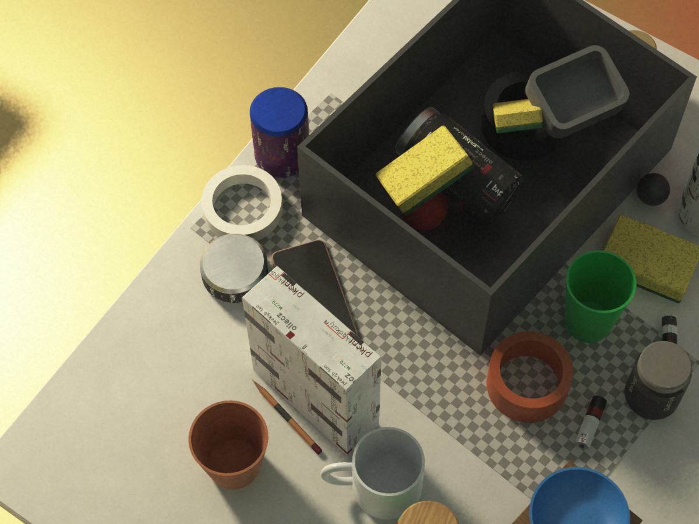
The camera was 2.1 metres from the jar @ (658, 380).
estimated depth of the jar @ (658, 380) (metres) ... 2.1
